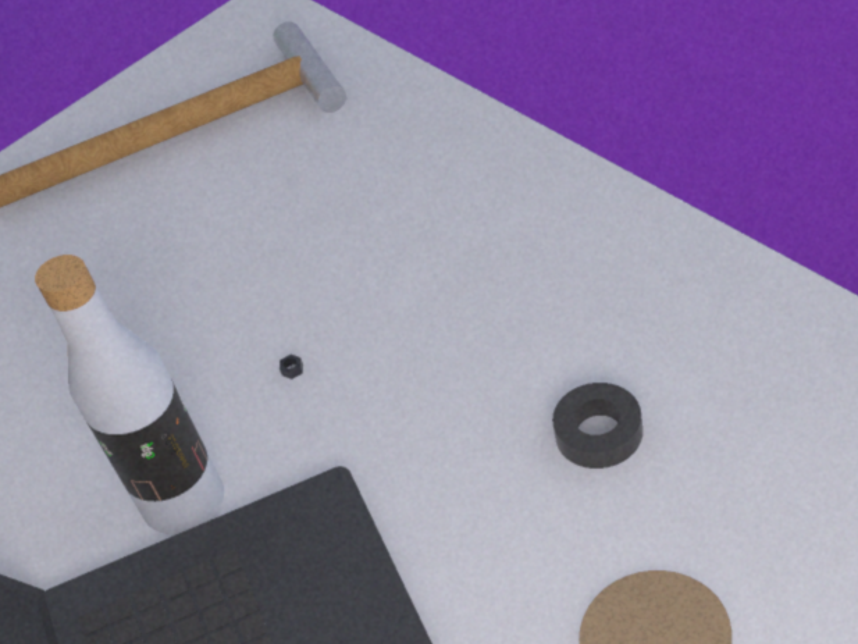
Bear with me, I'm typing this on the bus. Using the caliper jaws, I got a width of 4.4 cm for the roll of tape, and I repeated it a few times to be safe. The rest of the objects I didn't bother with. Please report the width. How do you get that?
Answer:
Actual size ~ 4.4 cm (given)
Answer: 4.4 cm
